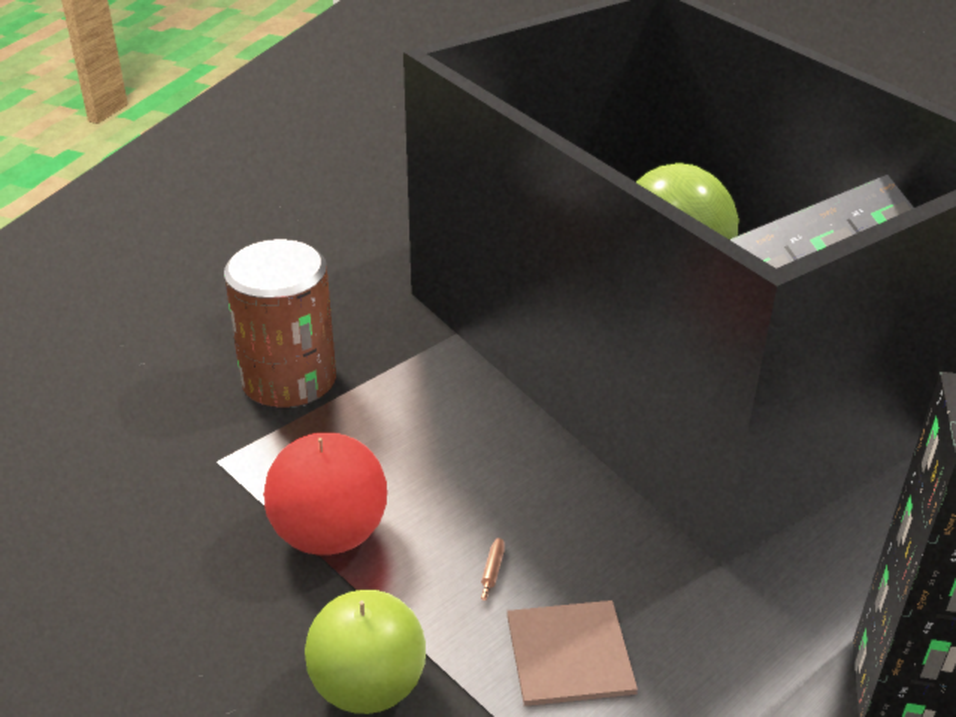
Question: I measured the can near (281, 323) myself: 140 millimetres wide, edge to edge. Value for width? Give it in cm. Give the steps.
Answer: Real size = 14.0 cm, as given
Answer: 14.0 cm
